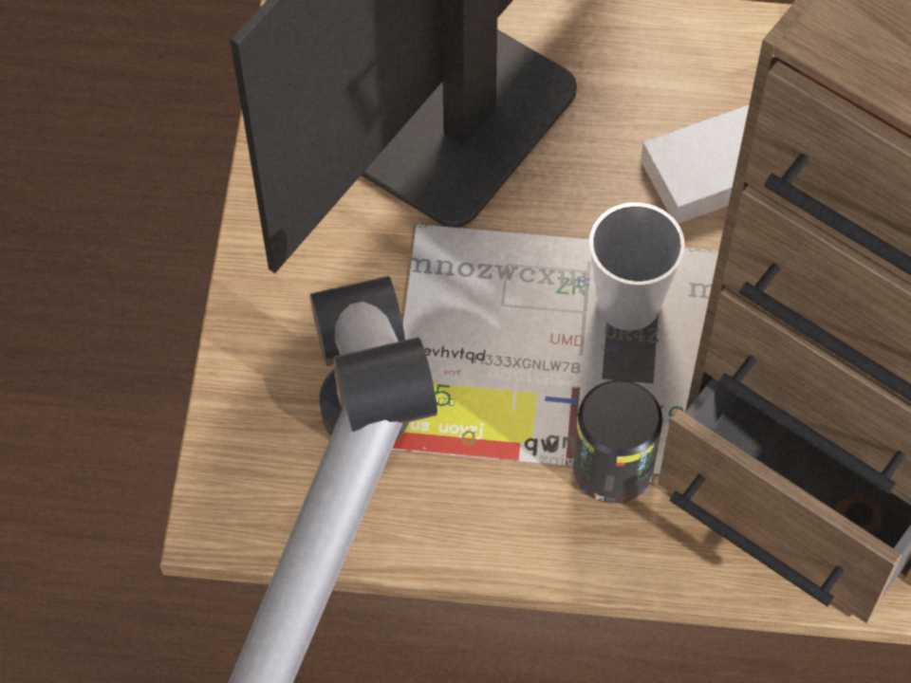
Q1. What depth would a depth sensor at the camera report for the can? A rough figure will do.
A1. 183 cm

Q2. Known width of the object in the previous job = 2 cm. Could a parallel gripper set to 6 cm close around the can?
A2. no

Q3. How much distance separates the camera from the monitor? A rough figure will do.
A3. 187 cm

